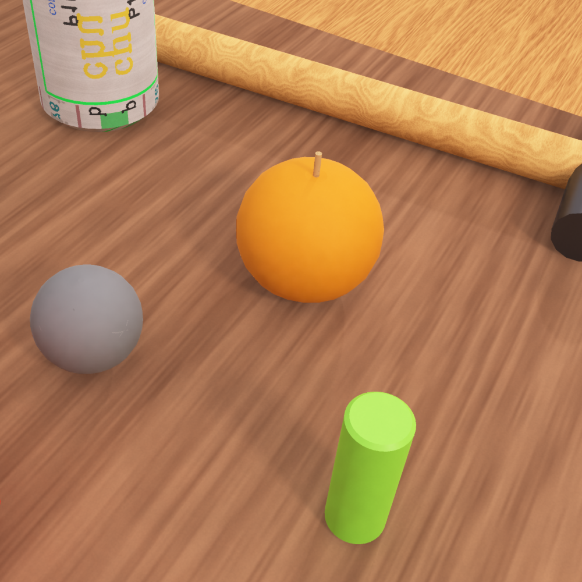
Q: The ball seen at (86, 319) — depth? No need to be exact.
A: The ball seen at (86, 319) sits about 27 cm away.
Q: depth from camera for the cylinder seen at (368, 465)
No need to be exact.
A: 22 cm, roughly.
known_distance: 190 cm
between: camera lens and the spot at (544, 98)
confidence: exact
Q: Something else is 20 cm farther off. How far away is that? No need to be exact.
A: That would be 210 cm.
